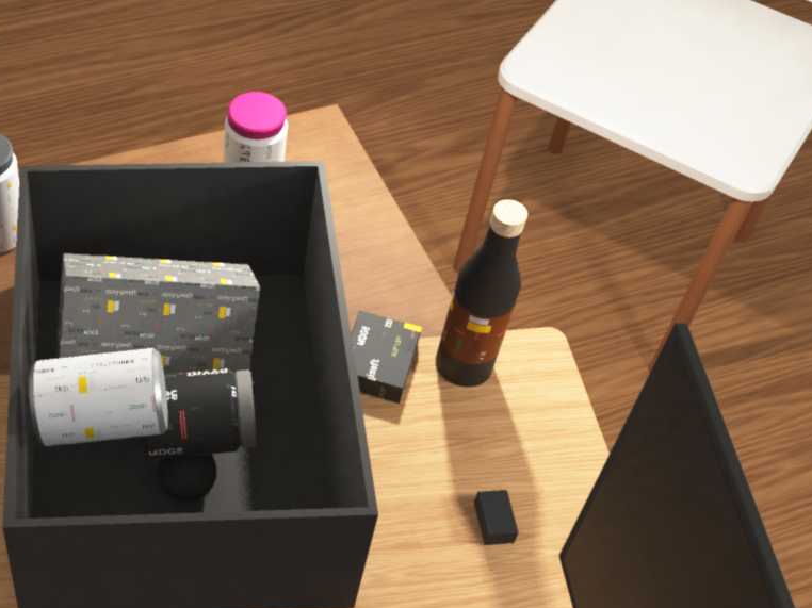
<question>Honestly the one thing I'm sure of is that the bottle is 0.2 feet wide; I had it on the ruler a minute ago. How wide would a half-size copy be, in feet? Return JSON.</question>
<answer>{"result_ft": 0.1}</answer>
